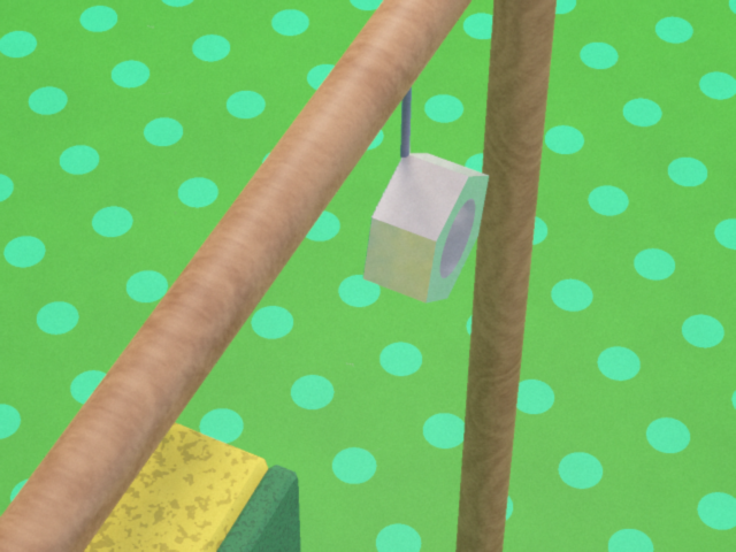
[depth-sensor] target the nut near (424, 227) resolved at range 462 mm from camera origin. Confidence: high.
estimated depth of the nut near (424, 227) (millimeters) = 462
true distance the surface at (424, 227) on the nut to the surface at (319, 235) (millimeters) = 494
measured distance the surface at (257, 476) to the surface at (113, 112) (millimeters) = 622
